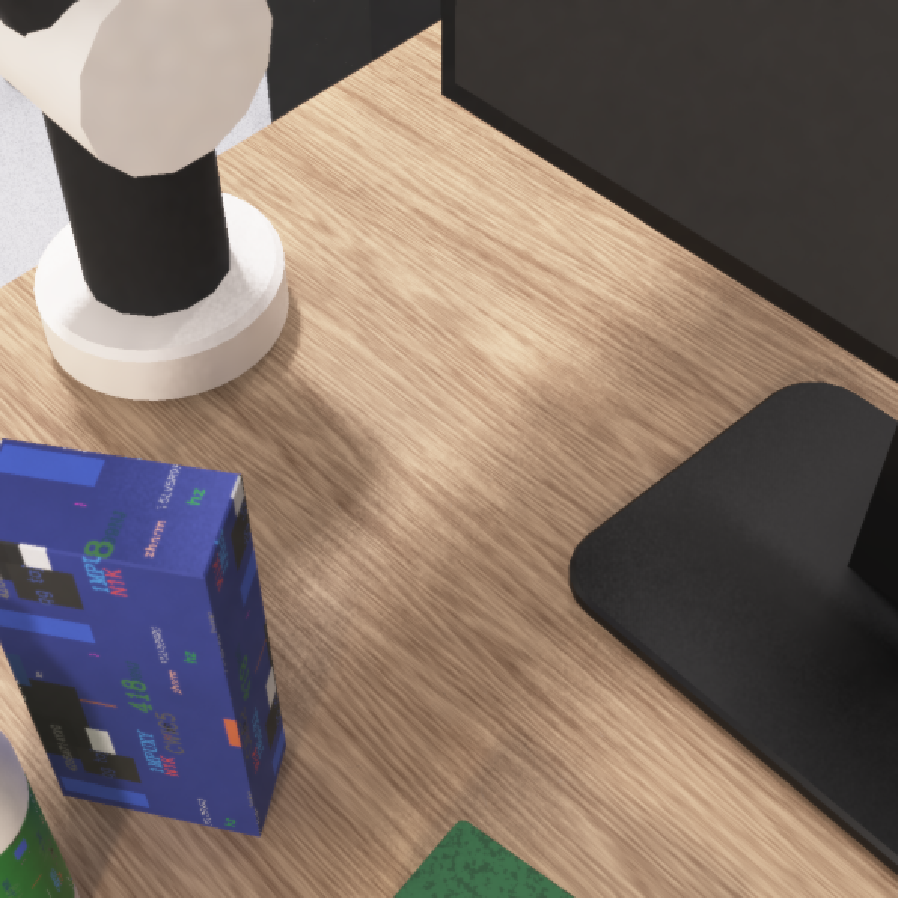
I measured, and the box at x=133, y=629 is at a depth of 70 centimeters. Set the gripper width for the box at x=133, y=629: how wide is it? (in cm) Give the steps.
Depth ≈ 70.0 cm (your figure)
Edge pixels: (6, 658), (264, 616)
Size in pixels = √((264 - 6)² + (658 - 616)²) = 261 px
Focal length ≈ 1520 px
Actual size = depth · size in pixels / focal length = 70.0 · 261 / 1520 = 12.0 cm
